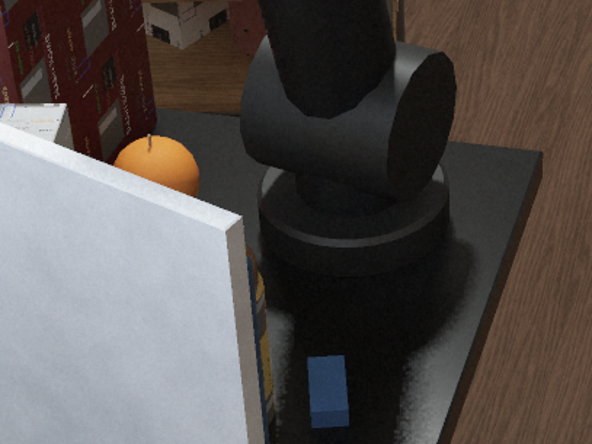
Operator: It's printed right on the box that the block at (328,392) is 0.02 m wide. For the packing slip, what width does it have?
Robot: 0.02 m
